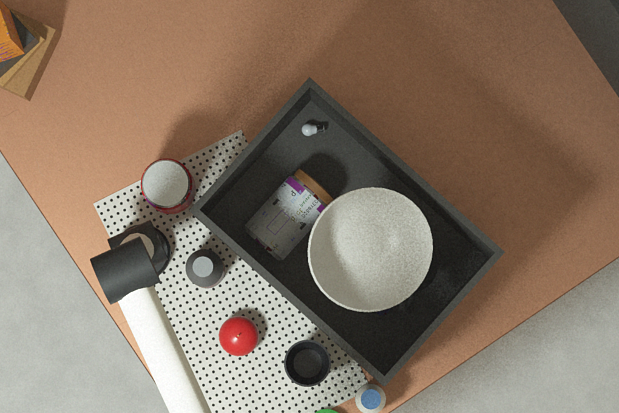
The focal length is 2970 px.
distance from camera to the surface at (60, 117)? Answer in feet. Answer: 14.9 ft.
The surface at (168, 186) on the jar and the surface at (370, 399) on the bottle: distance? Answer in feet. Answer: 1.4 ft.
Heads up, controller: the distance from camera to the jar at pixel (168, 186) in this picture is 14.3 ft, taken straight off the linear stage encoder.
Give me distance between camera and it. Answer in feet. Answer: 14.3 ft.
